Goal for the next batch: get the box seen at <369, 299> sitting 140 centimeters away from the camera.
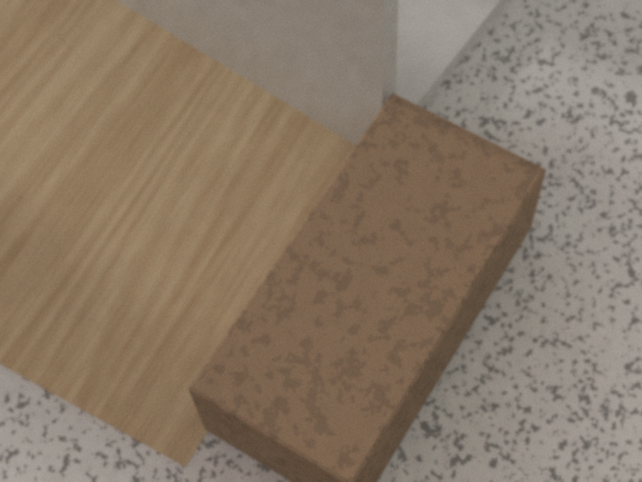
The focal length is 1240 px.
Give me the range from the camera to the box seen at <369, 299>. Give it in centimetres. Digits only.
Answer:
32
